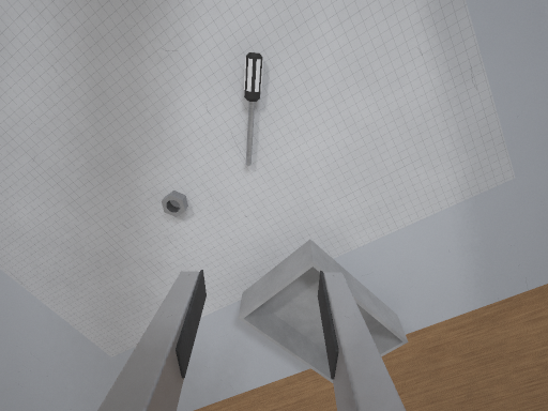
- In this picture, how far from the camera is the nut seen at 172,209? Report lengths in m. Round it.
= 0.37
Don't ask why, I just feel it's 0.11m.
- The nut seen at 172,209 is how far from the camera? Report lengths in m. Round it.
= 0.37
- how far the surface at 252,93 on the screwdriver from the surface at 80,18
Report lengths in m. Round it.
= 0.17
